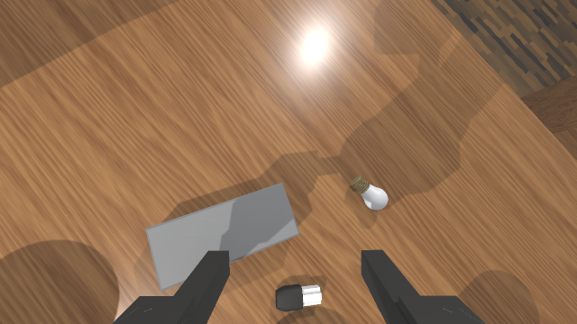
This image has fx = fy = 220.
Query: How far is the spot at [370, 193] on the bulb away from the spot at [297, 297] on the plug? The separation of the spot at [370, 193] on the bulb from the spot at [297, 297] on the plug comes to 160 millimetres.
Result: 160 millimetres
